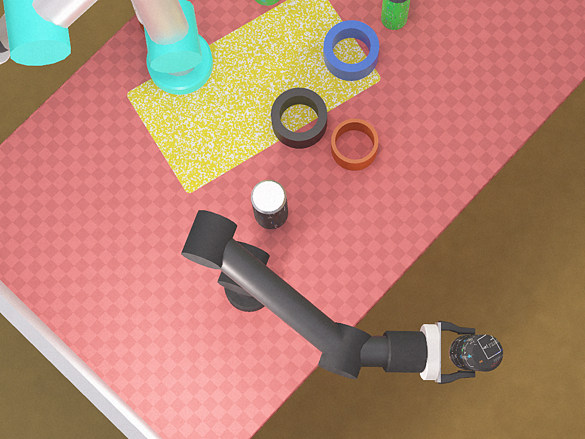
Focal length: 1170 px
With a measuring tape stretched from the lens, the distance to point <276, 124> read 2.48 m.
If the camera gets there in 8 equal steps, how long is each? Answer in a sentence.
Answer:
That comes to 0.31 m.
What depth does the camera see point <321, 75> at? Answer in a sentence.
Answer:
The depth is 2.56 m.
